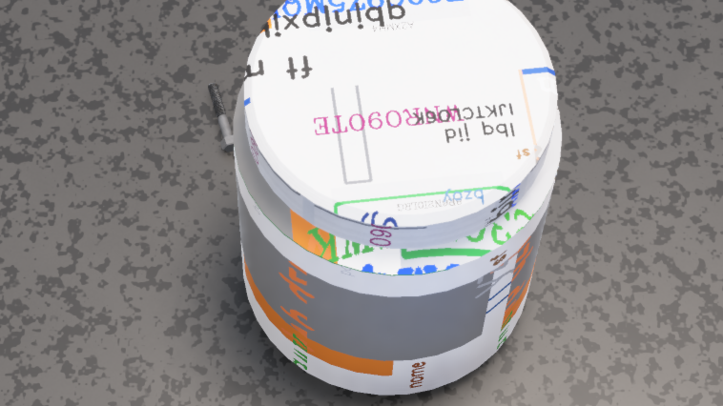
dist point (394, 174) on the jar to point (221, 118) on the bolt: 12.9 cm
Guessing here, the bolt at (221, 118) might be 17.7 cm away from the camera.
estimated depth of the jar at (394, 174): 40.6 cm
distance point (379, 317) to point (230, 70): 12.9 cm
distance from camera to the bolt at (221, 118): 52.4 cm
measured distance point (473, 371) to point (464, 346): 2.9 cm
